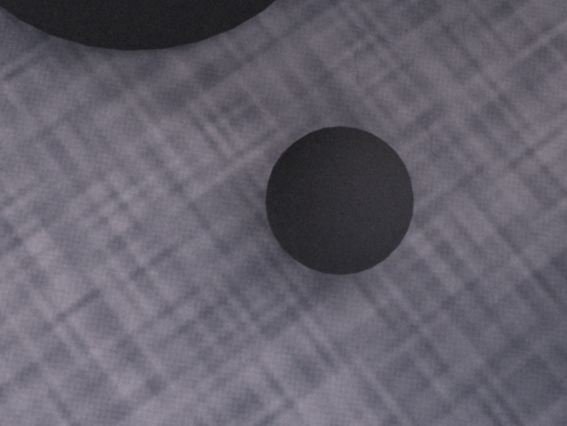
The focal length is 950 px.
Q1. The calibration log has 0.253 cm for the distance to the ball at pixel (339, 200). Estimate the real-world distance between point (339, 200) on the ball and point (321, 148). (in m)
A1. about 0.016 meters

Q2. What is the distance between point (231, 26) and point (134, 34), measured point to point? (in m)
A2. about 0.032 meters

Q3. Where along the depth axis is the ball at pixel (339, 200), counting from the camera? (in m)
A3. That 0.253 cm doesn't fit this picture. I'd estimate 0.253 meters.

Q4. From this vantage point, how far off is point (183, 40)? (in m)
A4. about 0.299 meters

